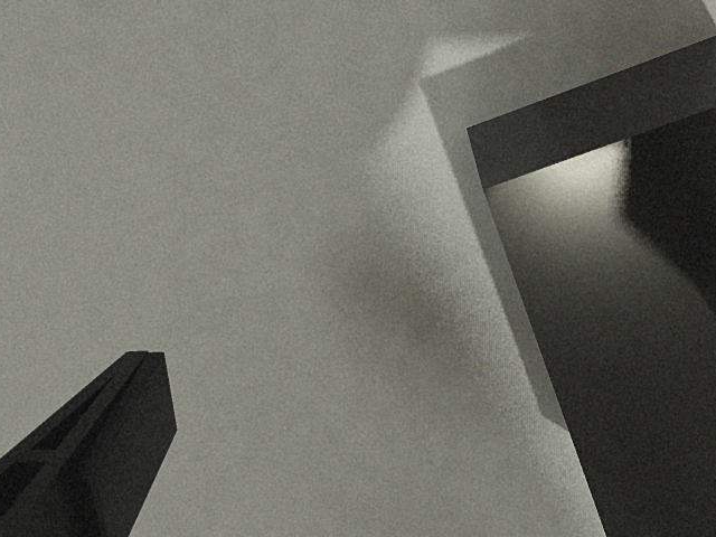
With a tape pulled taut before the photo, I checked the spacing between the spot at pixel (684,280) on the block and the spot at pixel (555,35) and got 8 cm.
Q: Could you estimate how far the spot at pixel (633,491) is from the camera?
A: About 20 cm.
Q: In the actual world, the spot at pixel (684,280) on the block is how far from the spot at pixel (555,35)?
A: 8 cm.
